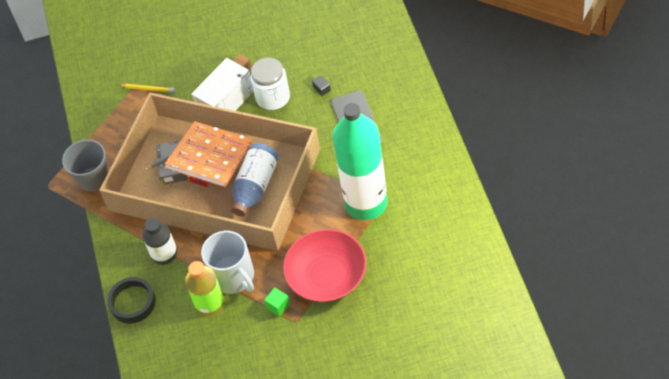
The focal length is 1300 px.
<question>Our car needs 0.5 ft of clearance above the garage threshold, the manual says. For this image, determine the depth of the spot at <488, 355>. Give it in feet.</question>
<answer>~8 ft</answer>
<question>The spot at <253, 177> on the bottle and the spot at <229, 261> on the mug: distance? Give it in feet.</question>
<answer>~0.6 ft</answer>
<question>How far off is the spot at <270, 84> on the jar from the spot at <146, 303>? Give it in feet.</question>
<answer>~1.7 ft</answer>
